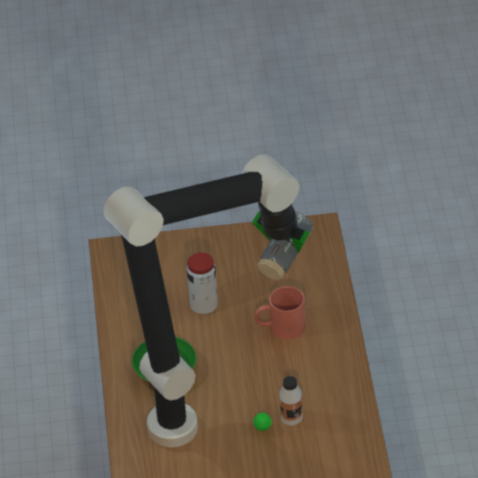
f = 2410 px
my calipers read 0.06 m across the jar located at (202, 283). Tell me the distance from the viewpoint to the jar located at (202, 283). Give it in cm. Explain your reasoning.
Physical span = 6.0 cm (as stated)
Edges: (188, 284), (216, 282)
Apparent span = √((216 − 188)² + (284 − 282)²) = 28 px
Distance from the camera = focal length × physical span / apparent span = 2410 × 6.0 / 28 = 516.4 cm
